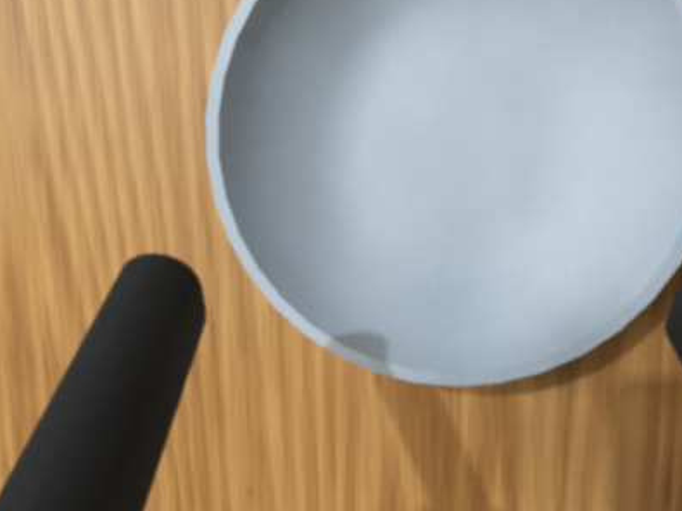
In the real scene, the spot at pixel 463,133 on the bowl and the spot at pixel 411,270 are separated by 0.037 metres, point to point.
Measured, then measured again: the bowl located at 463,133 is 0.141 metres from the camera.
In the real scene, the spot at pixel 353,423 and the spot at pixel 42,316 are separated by 0.092 metres, point to point.
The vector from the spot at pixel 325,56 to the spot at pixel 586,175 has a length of 0.064 metres.
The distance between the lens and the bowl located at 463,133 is 0.141 metres.
